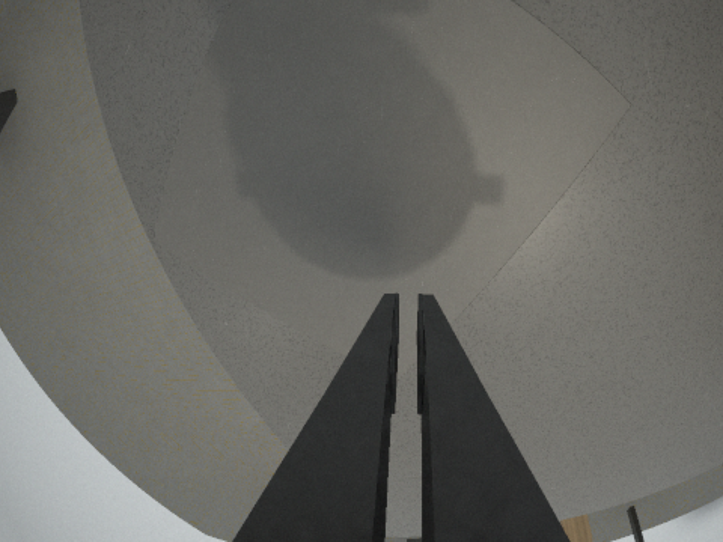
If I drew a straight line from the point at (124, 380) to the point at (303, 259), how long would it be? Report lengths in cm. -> 226.3 centimeters
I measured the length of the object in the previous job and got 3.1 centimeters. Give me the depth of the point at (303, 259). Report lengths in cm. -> 15.1 centimeters
